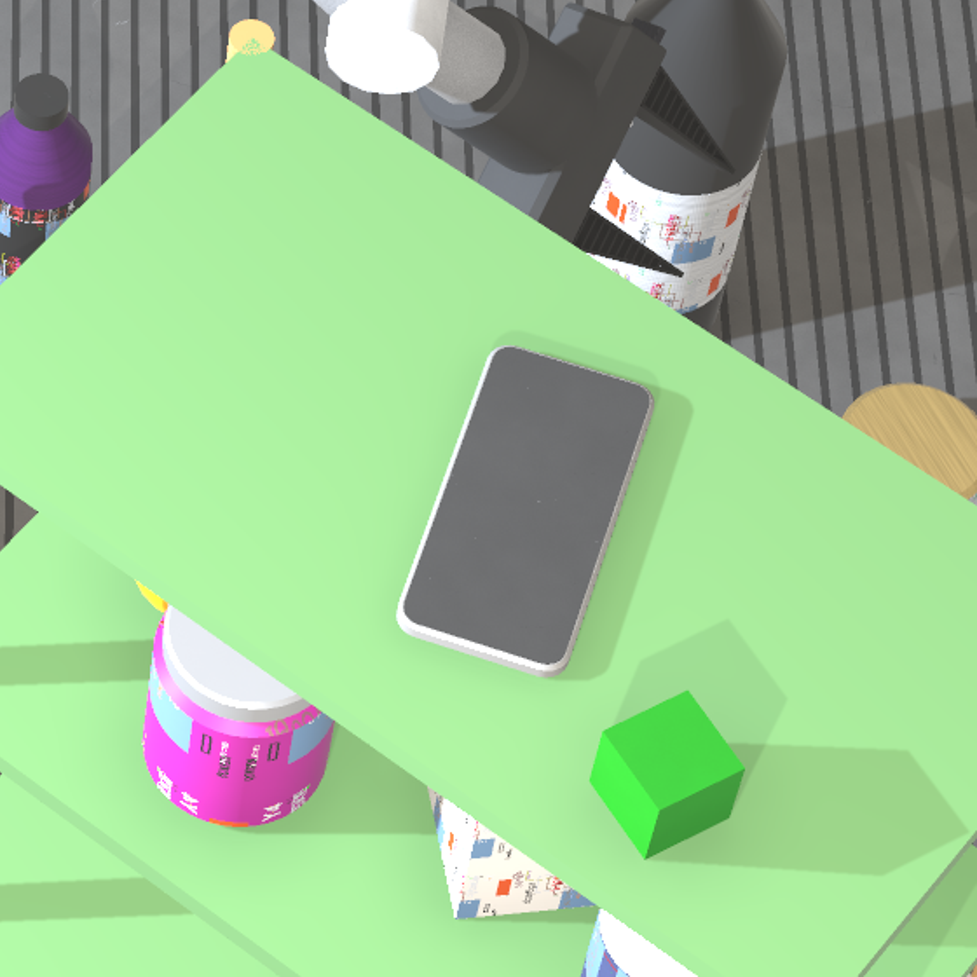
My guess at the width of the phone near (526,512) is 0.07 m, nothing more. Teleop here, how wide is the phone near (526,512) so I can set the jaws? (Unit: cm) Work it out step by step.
Distance ≈ 198.6 cm
Edges: (443, 482), (610, 538)
Size in pixels = sqrt((610 - 443)^2 + (538 - 482)^2) = 176 px
Focal length ≈ 5030 px
Physical size = distance * size in pixels / focal length = 198.6 * 176 / 5030 = 6.9 cm
